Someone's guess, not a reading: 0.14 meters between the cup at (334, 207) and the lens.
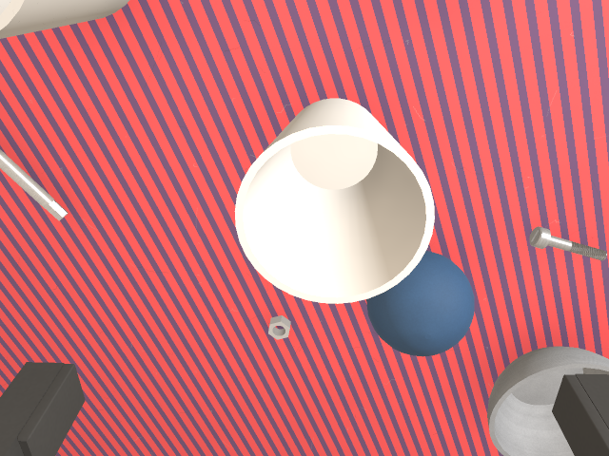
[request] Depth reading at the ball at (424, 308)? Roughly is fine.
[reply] 0.24 meters
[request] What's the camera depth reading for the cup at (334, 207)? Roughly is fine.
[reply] 0.25 meters
